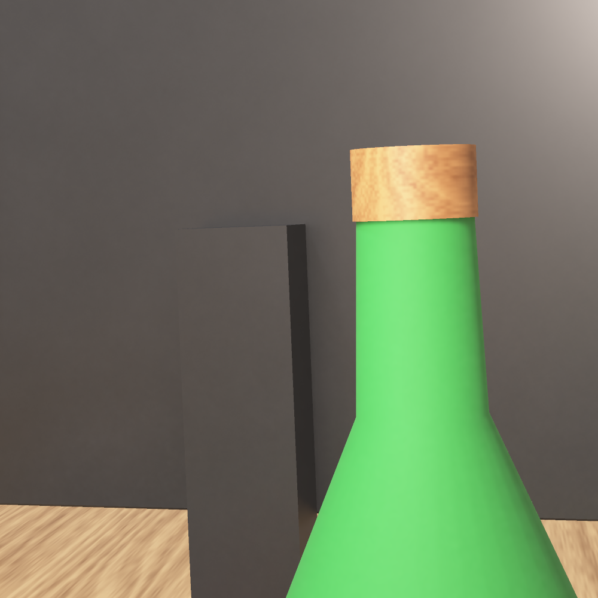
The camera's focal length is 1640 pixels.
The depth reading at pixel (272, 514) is 74.9 centimetres.
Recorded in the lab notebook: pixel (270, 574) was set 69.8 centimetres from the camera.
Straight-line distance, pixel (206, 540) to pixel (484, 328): 15 centimetres.
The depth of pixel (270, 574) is 69.8 centimetres.
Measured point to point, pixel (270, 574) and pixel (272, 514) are 2.6 centimetres apart.
